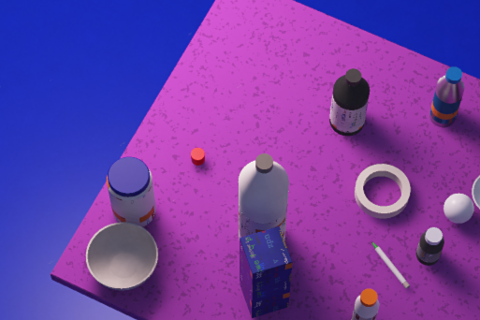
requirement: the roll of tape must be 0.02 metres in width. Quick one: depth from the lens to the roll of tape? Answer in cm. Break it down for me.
Physical span ≈ 10.4 cm
Opposite edges: (355, 191), (409, 191)
Span in the image = 409 − 355 = 54 px
Focal length ≈ 1360 px
Depth = focal length × physical span / span in the image = 1360 × 10.4 / 54 = 261.9 cm
